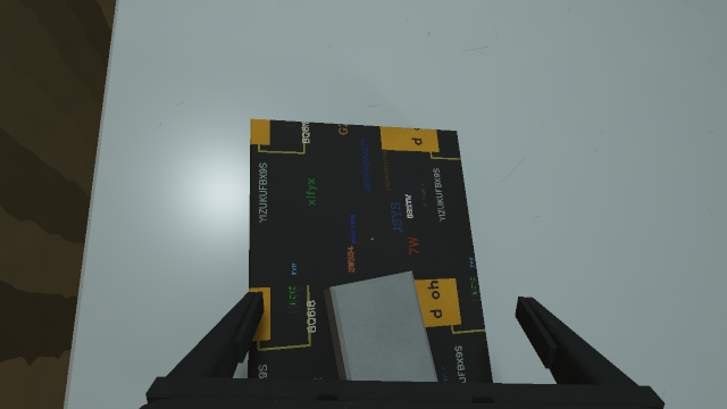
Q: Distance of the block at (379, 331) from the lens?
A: 0.142 meters
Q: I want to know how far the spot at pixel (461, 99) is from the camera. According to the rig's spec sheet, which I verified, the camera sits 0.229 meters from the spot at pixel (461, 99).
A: 0.229 meters
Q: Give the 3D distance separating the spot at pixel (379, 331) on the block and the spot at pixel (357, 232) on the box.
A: 0.044 meters
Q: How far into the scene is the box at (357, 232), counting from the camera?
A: 0.169 meters
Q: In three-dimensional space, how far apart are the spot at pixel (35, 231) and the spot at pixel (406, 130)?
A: 0.648 meters
